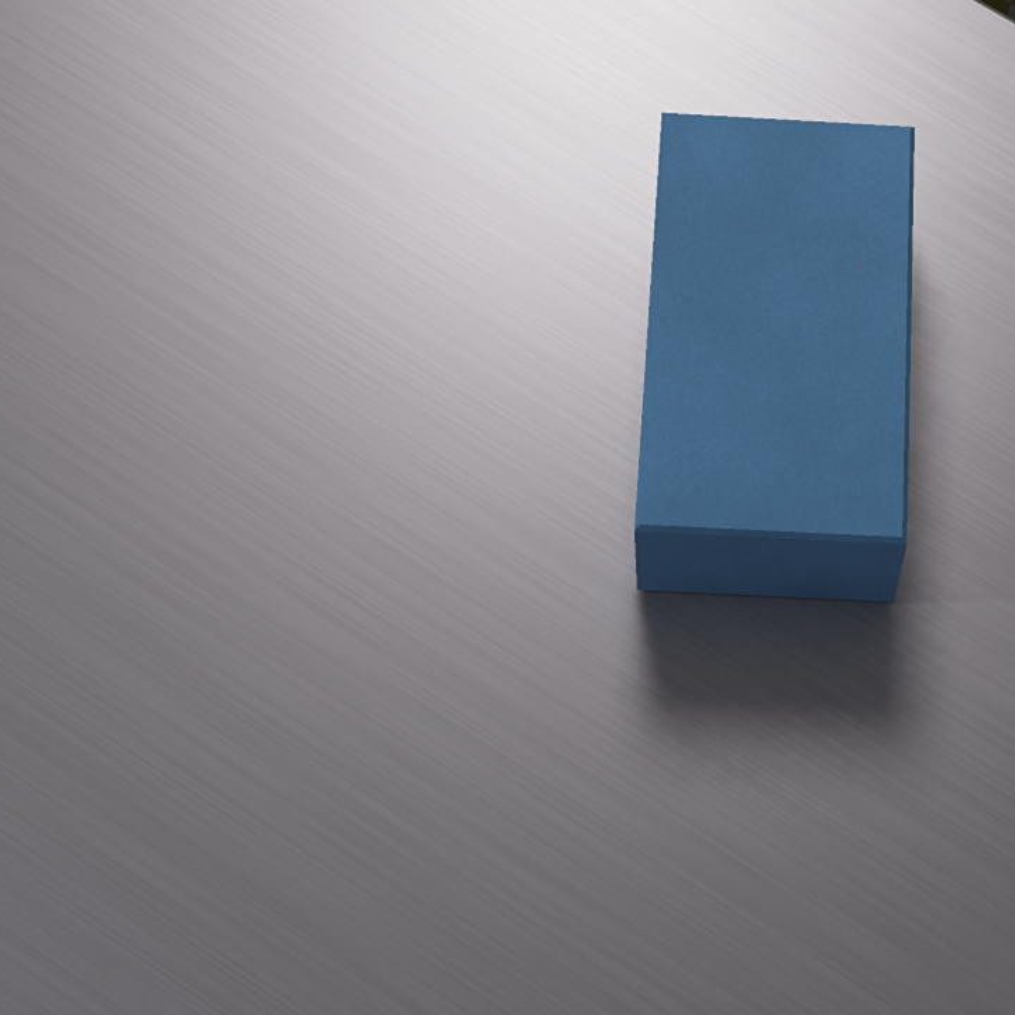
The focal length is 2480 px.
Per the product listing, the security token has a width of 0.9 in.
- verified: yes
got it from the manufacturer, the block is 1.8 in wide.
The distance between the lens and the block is 16.9 in.
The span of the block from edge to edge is 1.8 in.
